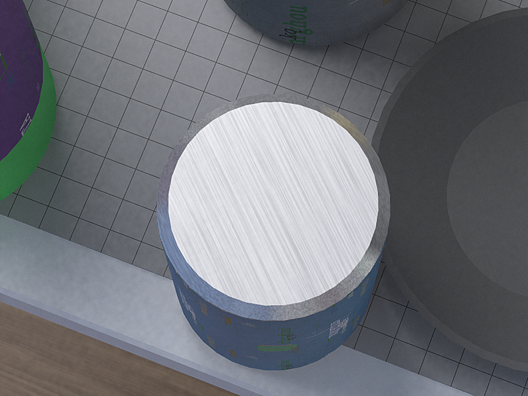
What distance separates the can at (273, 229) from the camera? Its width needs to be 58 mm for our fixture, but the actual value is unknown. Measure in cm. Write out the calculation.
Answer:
Real span ~ 7.3 cm
Opposite edges: (168, 262), (389, 197)
Span in the image = sqrt((389 - 168)**2 + (262 - 197)**2) = 230 px
Focal length ~ 1740 px
Distance from the camera = focal length * real span / span in the image = 1740 * 7.3 / 230 = 55.2 cm
